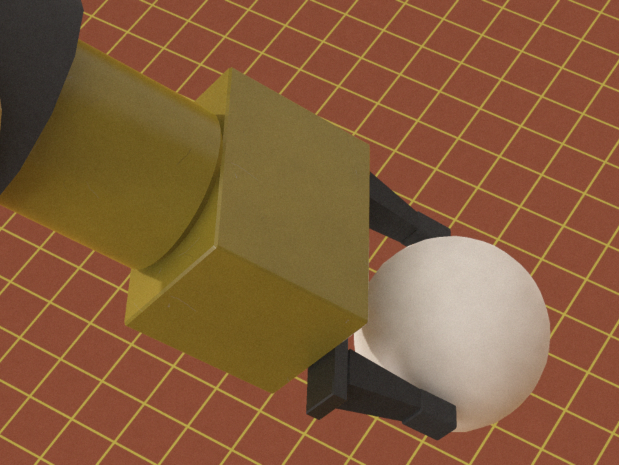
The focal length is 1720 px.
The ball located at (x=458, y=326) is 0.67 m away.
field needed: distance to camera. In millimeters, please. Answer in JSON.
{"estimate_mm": 670}
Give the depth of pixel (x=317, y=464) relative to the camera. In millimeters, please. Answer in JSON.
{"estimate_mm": 961}
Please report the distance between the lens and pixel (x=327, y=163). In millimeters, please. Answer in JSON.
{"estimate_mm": 666}
